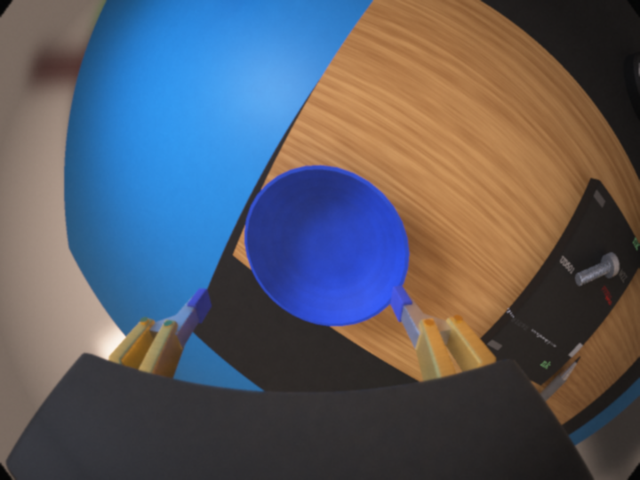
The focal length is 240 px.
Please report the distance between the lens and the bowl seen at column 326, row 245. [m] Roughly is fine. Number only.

0.22

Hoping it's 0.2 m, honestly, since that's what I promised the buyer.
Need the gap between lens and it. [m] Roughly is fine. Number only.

0.22

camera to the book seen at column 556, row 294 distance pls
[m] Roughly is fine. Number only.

0.15

